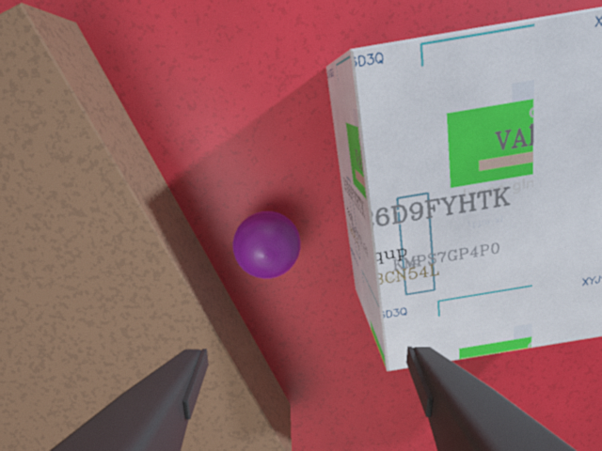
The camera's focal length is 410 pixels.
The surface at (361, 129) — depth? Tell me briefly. The surface at (361, 129) has a depth from the camera of 14 cm.
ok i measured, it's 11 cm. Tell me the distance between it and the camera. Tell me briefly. The distance from the camera to the surface at (361, 129) is 11 cm.
